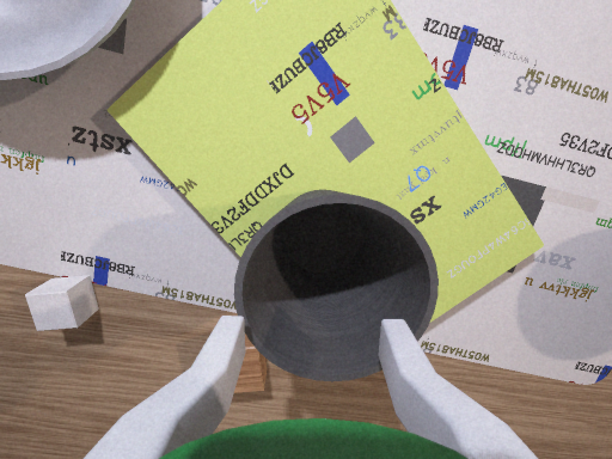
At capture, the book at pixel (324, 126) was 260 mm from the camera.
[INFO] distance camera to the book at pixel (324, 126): 260 mm.
